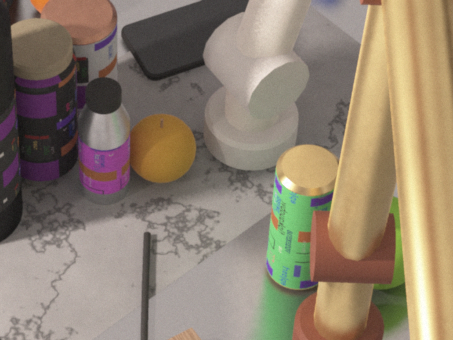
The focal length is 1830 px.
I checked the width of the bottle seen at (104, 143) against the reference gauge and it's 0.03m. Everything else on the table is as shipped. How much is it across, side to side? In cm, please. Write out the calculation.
Physical size = 3.0 cm, as given
Answer: 3.0 cm
